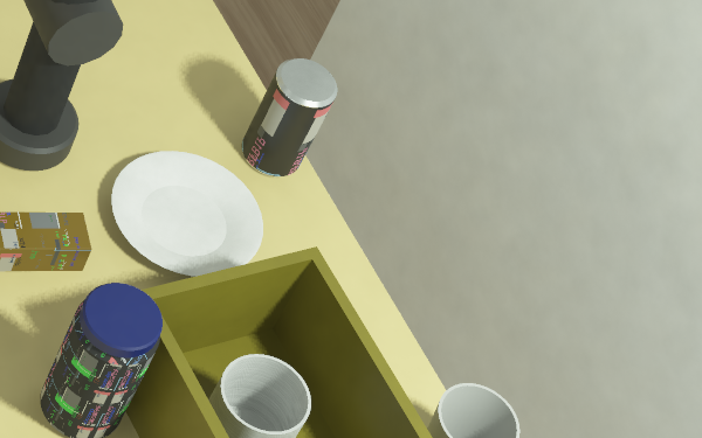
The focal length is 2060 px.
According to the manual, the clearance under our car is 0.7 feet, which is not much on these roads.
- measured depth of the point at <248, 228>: 6.9 feet.
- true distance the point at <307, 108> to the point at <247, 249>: 0.5 feet.
